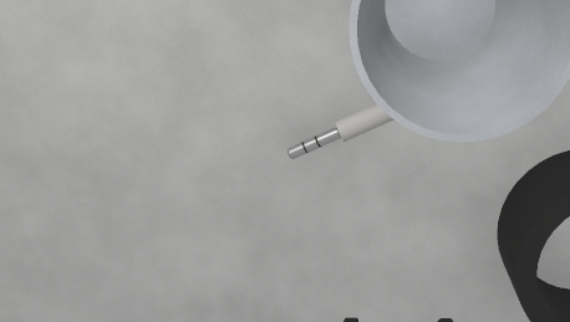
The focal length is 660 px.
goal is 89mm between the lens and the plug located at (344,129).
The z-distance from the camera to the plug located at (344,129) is 343mm.
